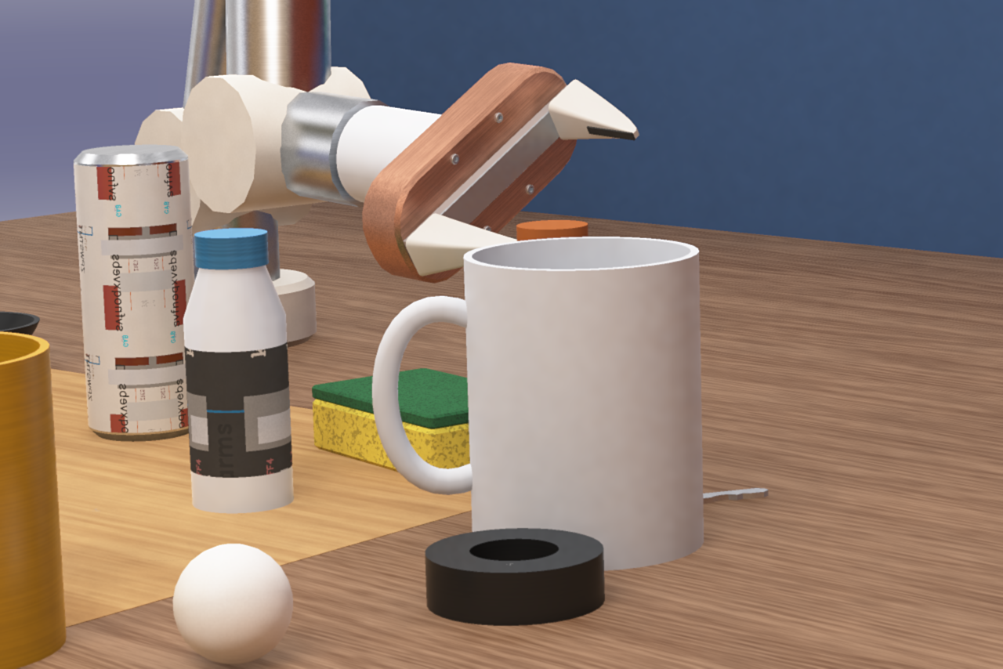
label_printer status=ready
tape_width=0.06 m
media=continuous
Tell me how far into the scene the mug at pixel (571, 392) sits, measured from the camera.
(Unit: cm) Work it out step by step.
Actual size: about 12.4 cm
Edge pixels: (373, 407), (700, 402)
Size in pixels = sqrt((700 - 373)^2 + (407 - 402)^2) = 327 px
Focal length: about 2720 px
Distance from the camera = focal length * actual size / size in pixels = 2720 * 12.4 / 327 = 103.1 cm
